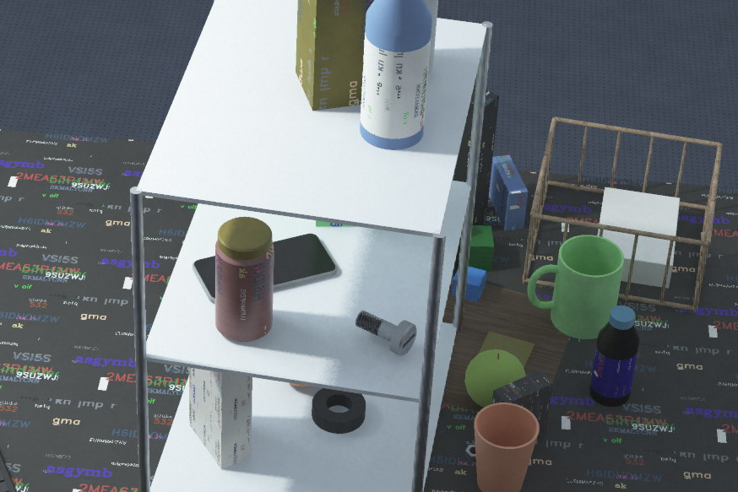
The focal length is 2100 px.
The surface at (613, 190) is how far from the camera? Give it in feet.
9.5
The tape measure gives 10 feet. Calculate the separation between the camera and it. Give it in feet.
10
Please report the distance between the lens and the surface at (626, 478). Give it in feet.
8.8
